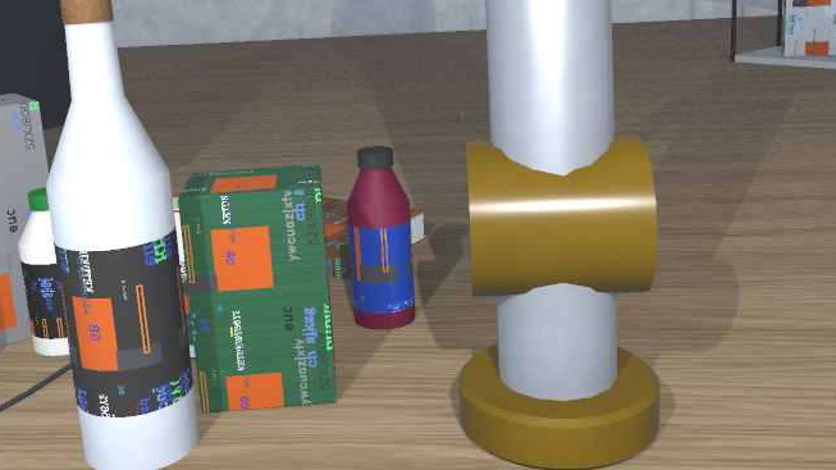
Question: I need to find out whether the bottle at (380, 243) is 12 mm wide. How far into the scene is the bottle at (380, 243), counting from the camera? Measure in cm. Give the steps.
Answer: Physical size ≈ 5.0 cm
Opposite edges: (350, 239), (410, 236)
Apparent size = √((410 − 350)² + (239 − 236)²) = 60 px
Focal length ≈ 960 px
Depth = focal length × physical size ÷ apparent size = 960 × 5.0 ÷ 60 = 80.0 cm
